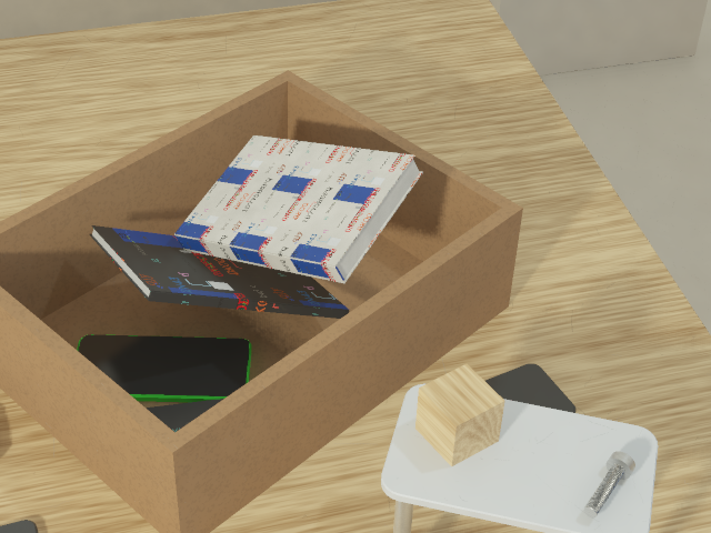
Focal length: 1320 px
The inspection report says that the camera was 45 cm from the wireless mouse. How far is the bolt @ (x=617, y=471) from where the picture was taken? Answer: Approx. 92.7 cm
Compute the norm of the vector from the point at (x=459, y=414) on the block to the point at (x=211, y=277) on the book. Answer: Approx. 30.9 cm
